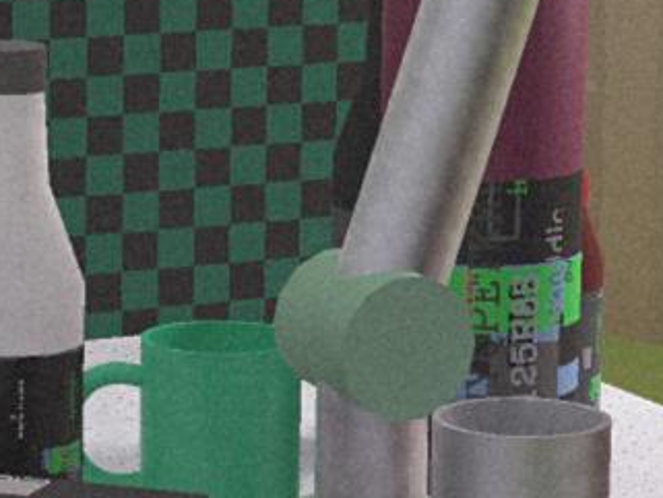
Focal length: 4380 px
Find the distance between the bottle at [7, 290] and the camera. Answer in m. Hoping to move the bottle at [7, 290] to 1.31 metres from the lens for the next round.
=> Roughly 1.68 metres
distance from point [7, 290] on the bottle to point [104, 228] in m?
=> Roughly 0.58 metres
